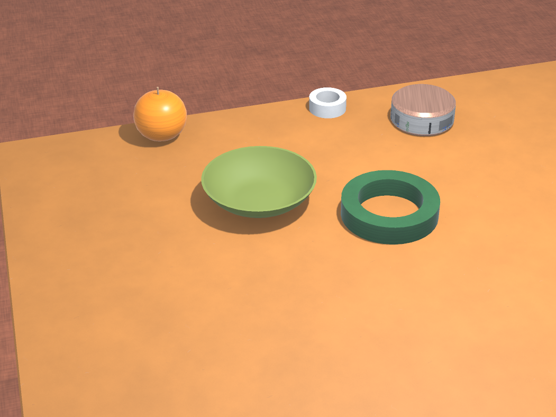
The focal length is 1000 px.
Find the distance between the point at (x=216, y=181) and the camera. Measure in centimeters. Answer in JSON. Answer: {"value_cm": 120.9}
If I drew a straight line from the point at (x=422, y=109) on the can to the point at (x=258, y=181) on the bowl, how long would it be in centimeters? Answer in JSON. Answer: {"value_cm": 24.4}
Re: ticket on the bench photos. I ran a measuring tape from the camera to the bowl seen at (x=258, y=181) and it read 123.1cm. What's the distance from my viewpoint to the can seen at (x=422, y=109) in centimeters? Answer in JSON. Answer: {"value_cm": 130.5}
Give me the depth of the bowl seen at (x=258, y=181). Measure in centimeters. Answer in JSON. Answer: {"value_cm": 123.1}
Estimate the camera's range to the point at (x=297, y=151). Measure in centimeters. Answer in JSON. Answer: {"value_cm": 129.2}
